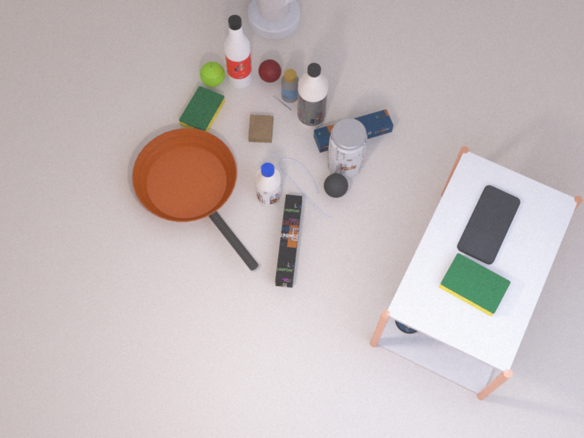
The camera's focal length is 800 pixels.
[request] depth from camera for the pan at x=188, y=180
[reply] Looks like 1.88 m.
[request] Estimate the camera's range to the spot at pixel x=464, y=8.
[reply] Maybe 2.09 m.
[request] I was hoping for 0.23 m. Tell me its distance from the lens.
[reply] I'd say 2.09 m.
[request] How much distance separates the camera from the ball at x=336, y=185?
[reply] Approximately 1.82 m.
